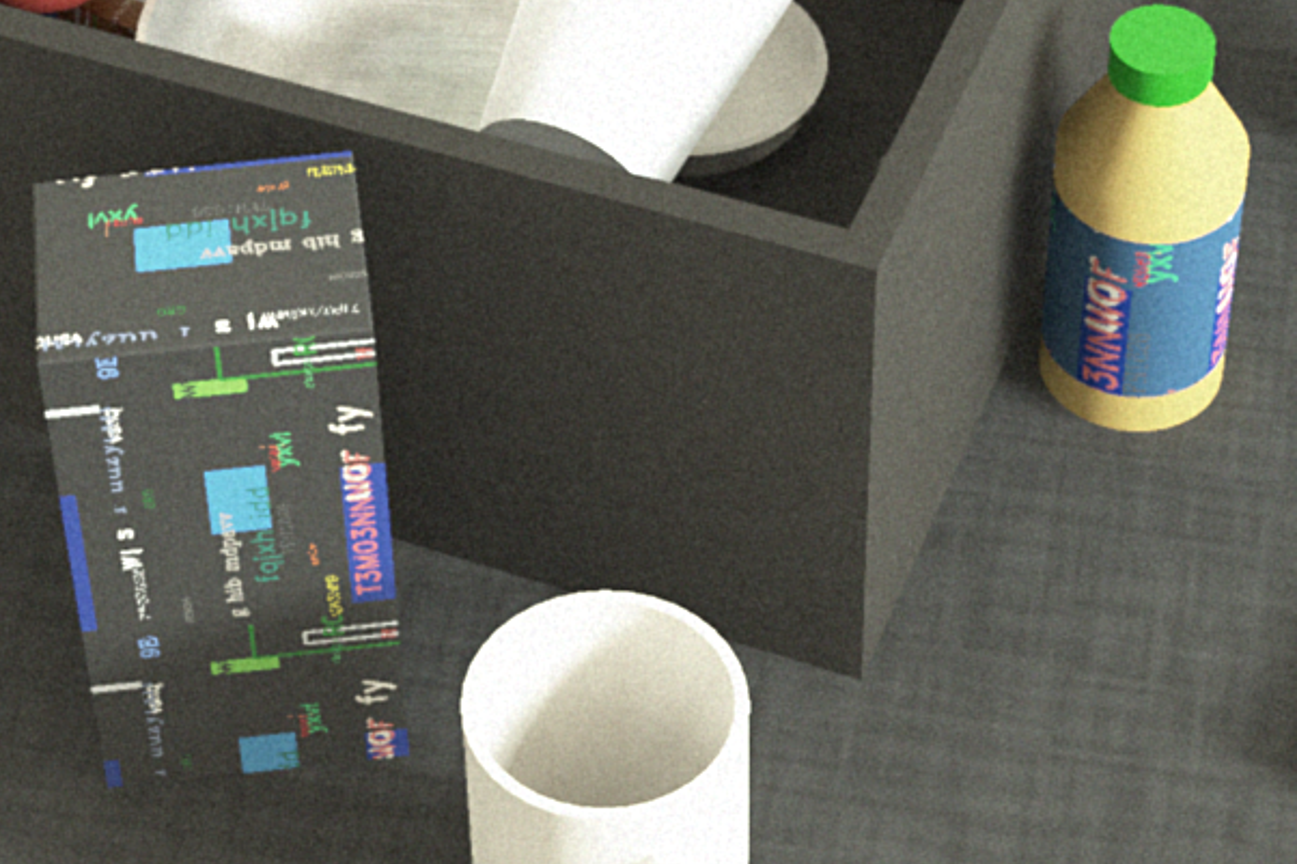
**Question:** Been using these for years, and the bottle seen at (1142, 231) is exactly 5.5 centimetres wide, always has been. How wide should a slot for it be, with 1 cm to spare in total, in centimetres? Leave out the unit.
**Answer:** 6.5

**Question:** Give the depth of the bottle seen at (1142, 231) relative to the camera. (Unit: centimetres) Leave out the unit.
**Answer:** 116.8

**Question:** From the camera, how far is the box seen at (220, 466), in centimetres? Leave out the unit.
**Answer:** 105.4

